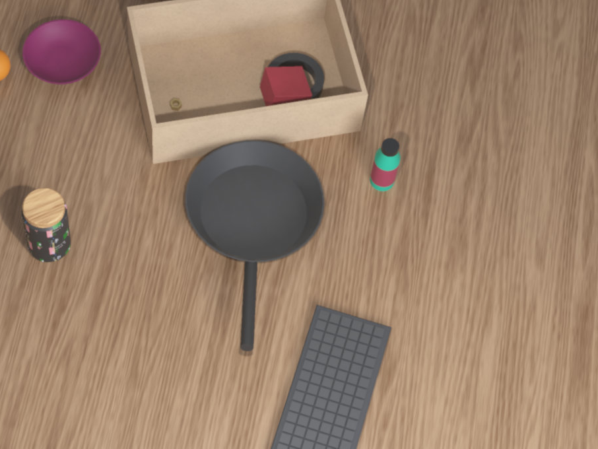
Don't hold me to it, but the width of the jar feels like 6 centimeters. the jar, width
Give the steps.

Distance ≈ 249.0 cm
Edges: (24, 227), (68, 222)
Size in the image = √((68 − 24)² + (227 − 222)²) = 44 px
Focal length ≈ 1510 px
Physical size = distance × size in the image / focal length = 249.0 × 44 / 1510 = 7.3 cm
